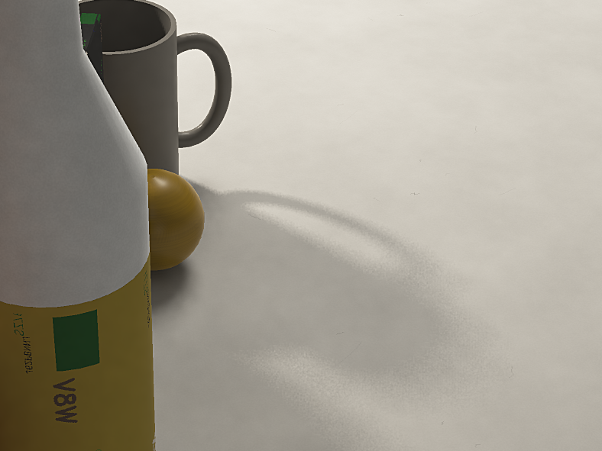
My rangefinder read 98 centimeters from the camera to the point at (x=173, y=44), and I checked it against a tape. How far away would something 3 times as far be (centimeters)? It works out to 294 cm.
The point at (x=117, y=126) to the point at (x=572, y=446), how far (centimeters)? 35.8 cm
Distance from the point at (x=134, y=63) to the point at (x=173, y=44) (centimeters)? It comes to 3.6 cm.
